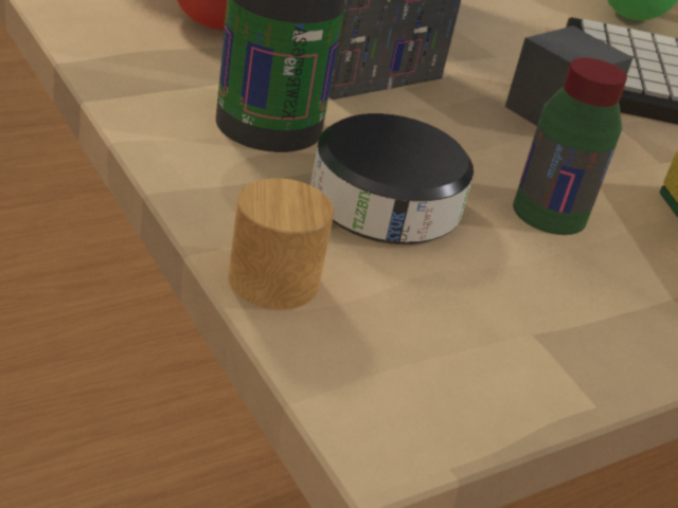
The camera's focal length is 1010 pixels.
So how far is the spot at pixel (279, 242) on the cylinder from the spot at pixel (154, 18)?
318 mm.
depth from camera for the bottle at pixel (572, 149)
528 mm.
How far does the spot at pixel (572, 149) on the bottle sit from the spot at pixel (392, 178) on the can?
98 mm.
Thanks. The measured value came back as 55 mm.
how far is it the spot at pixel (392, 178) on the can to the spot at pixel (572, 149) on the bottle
55 mm.
